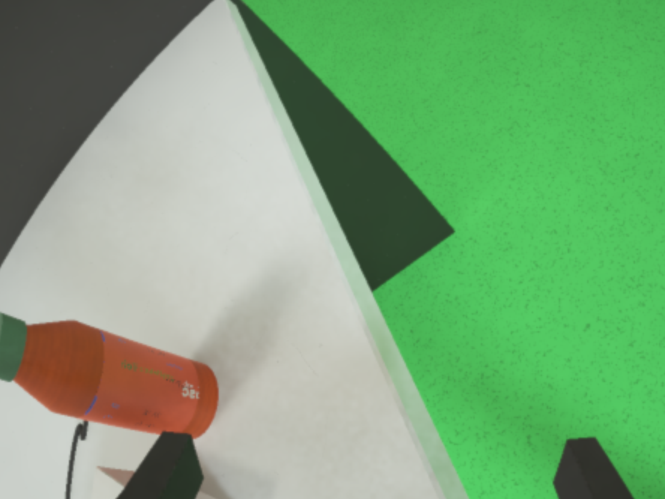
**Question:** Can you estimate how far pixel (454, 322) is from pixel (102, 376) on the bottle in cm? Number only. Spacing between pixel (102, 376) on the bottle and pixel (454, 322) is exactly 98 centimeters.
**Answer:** 98

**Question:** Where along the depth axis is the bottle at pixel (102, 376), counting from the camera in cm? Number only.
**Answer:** 21.4

